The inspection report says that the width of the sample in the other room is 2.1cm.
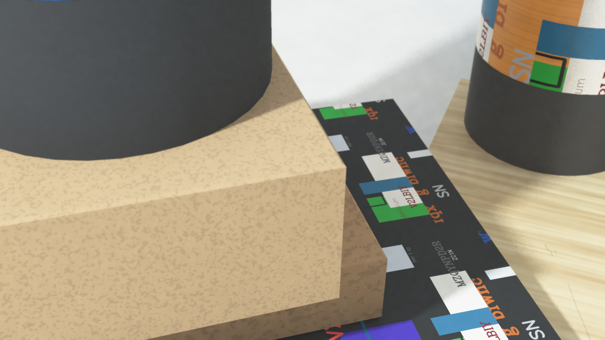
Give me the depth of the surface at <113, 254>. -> Around 17.3cm.
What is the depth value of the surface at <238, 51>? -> Roughly 18.4cm from the viewpoint.
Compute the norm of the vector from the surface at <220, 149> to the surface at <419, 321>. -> 9.1cm
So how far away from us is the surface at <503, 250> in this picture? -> Roughly 28.4cm from the viewpoint.
